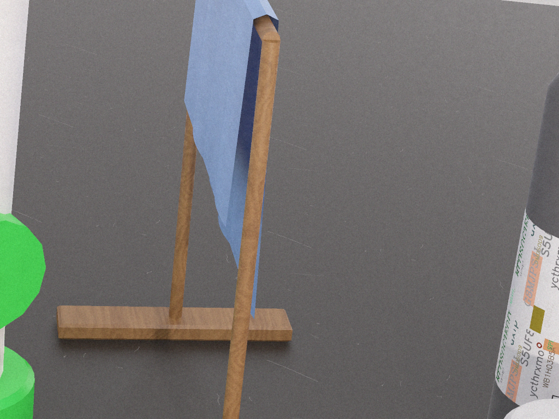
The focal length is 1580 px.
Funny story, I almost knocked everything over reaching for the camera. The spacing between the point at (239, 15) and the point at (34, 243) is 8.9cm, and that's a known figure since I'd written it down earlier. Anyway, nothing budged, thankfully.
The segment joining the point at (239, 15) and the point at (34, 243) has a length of 8.9cm.
